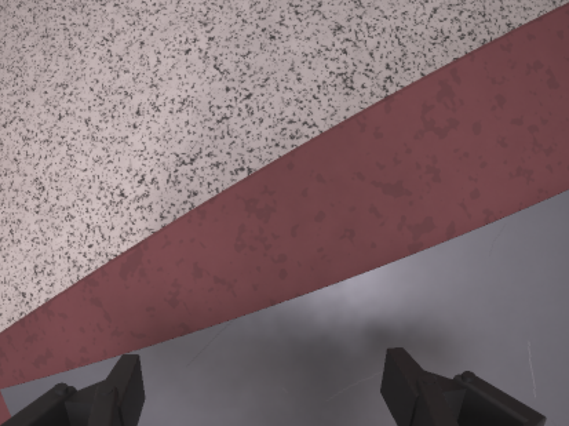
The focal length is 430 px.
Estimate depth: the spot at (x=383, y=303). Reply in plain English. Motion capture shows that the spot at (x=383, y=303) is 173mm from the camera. It's 173mm, as stated.
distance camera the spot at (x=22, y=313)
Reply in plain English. It's 994mm away.
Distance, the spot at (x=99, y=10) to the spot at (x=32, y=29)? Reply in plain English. It comes to 230mm.
